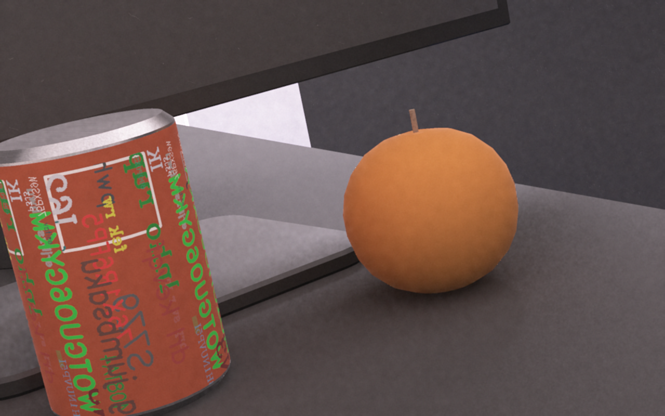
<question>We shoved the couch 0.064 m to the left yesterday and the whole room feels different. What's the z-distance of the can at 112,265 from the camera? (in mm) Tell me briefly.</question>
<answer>422 mm.</answer>
